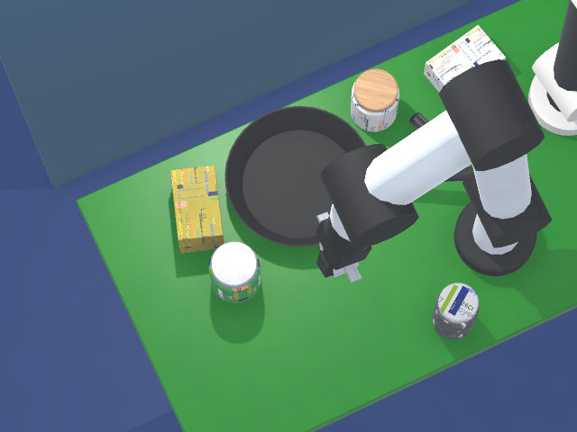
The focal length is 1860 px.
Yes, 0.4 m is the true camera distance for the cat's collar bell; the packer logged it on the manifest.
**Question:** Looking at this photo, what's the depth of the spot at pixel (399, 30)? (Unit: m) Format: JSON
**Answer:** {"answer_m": 4.1}

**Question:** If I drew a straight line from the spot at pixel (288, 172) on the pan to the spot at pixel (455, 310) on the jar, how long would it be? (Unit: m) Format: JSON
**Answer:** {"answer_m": 0.4}

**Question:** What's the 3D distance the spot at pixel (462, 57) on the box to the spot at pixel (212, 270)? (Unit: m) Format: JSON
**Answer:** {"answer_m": 0.6}

